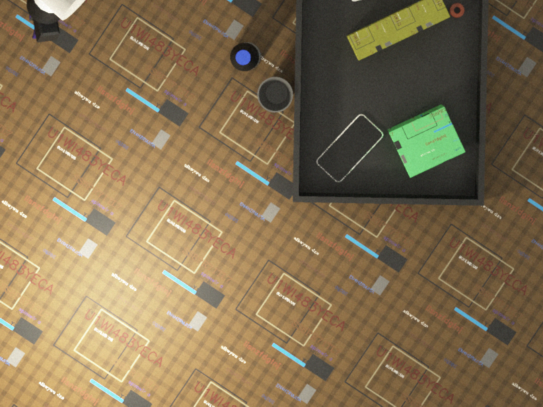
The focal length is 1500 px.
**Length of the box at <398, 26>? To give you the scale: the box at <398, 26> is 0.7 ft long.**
That's given as 0.7 ft.

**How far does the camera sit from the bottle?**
The camera is 10.5 ft from the bottle.

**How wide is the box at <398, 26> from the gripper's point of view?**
0.2 ft

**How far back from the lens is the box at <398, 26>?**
10.4 ft from the camera.

